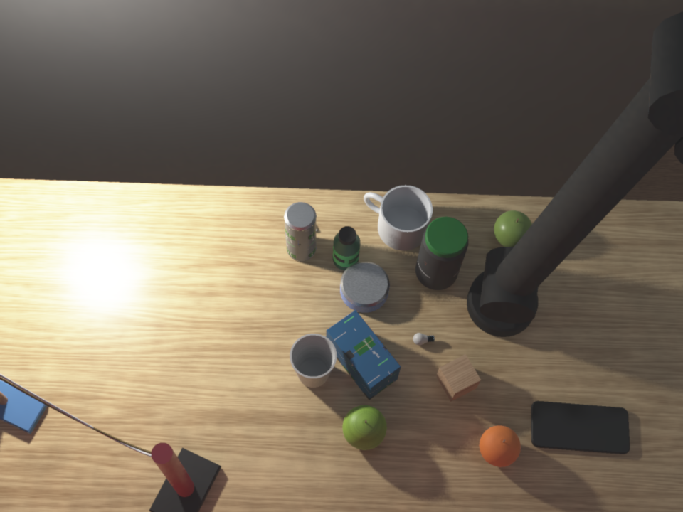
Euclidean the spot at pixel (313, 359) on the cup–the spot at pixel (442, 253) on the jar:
0.3m
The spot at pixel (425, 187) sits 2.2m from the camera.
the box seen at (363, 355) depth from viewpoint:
1.5m
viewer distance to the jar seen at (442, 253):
1.5m
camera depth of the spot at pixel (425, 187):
2.2m
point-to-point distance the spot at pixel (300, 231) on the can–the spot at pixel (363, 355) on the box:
0.2m
